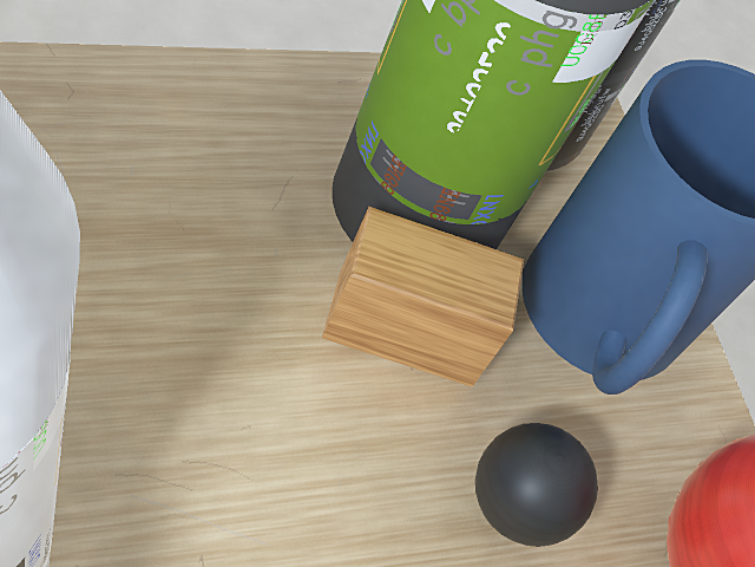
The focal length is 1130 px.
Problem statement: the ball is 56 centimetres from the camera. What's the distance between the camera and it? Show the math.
Distance from the camera ≈ 56.0 cm (given)
There's nothing to calculate: the depth is 56.0 cm.
